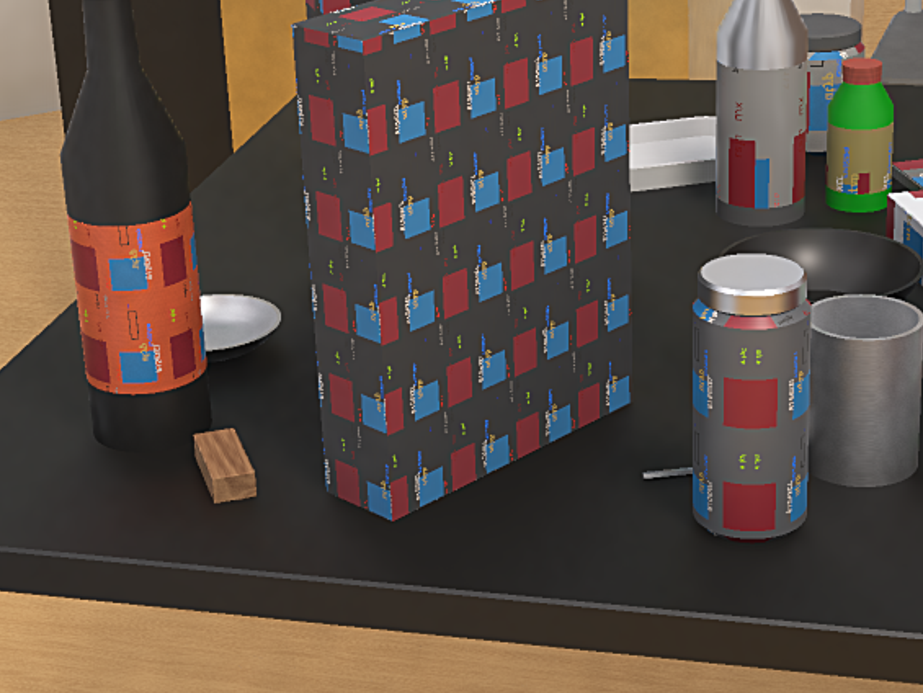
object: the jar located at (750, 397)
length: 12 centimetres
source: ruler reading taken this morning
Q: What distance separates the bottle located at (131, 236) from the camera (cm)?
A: 94.8 centimetres
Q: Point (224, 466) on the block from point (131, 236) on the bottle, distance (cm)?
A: 11.3 centimetres
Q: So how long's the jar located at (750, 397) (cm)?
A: 12 centimetres
